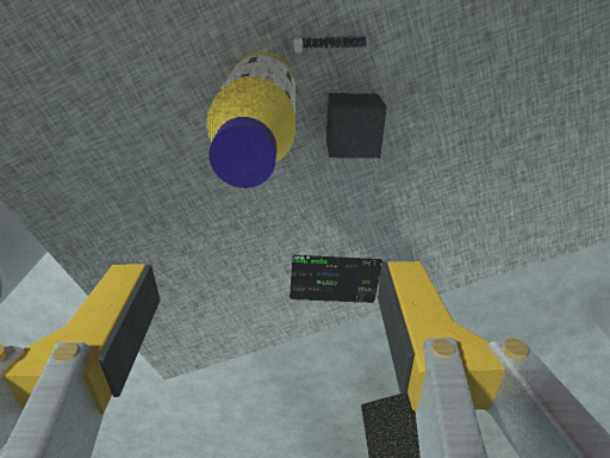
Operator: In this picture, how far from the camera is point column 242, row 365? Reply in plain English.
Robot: It's 58.8 inches away.
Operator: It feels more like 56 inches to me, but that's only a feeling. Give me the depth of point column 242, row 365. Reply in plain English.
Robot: 58.8 inches, roughly.
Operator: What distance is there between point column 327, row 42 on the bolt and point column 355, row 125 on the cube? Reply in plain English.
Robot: Close to 2.3 inches.
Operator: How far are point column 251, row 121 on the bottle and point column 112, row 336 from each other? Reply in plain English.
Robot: 4.7 inches or so.
